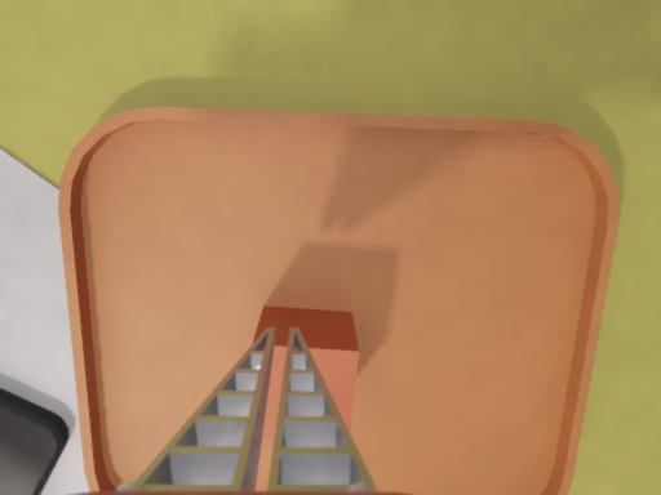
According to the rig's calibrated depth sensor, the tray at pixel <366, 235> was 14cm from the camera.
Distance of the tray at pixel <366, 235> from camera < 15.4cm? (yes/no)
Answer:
Yes
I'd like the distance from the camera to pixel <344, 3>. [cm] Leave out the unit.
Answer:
12.8
